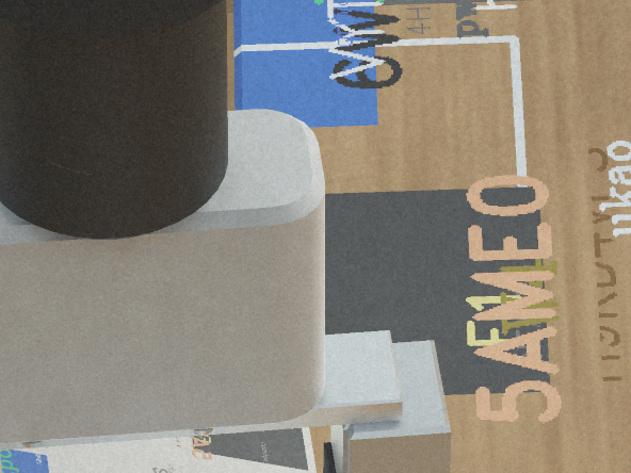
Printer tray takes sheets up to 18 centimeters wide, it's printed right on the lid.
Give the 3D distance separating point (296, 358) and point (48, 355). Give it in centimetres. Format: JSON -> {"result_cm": 5}
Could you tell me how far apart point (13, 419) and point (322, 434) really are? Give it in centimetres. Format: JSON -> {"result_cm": 26}
